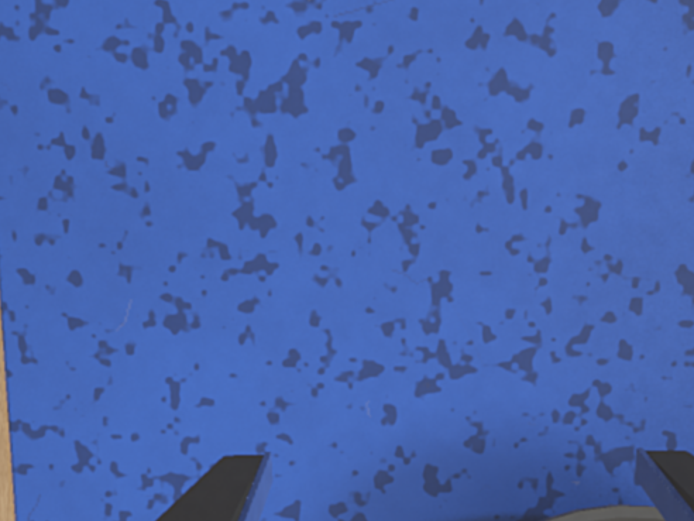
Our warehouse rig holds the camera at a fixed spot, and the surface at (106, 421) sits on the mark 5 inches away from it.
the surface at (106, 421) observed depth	5 inches
